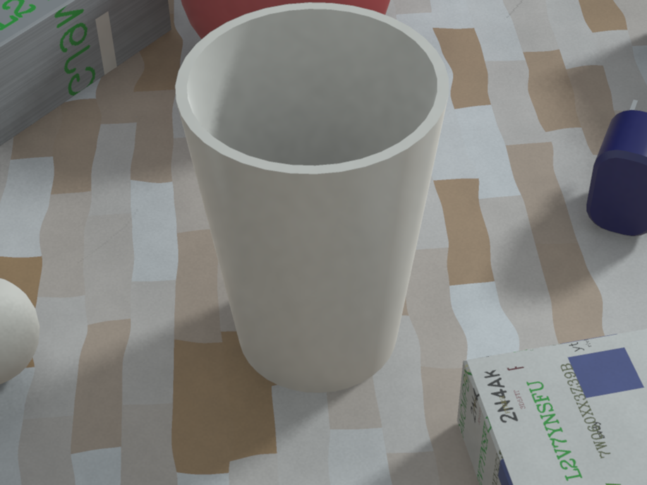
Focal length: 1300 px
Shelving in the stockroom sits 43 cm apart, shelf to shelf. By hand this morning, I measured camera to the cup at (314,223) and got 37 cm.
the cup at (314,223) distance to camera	37 cm
